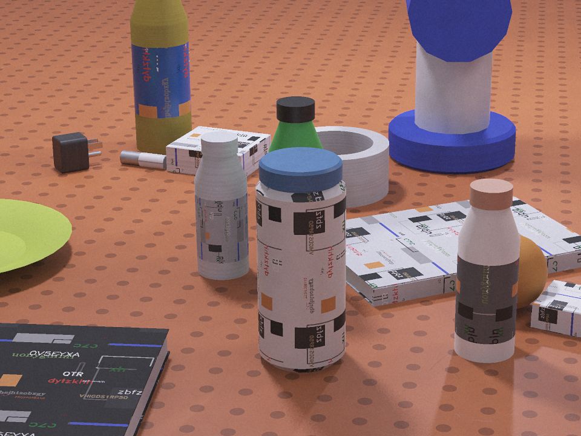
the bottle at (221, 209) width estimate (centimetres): 4.2
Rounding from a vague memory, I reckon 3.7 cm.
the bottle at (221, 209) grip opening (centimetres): 4.2
